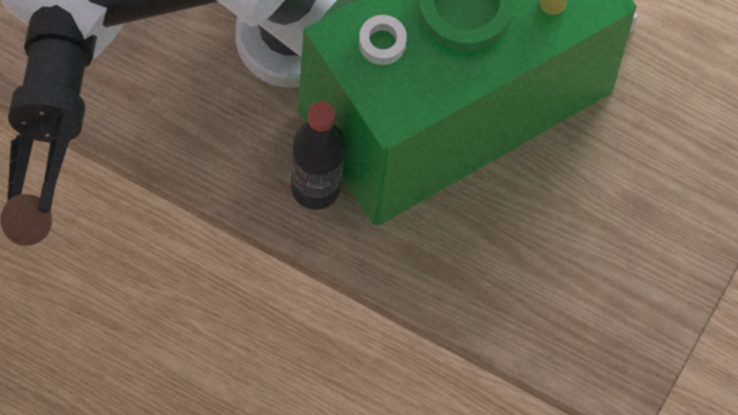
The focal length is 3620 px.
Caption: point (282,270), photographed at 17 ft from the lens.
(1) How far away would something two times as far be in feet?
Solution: 34
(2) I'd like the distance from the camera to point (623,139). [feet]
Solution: 14.7
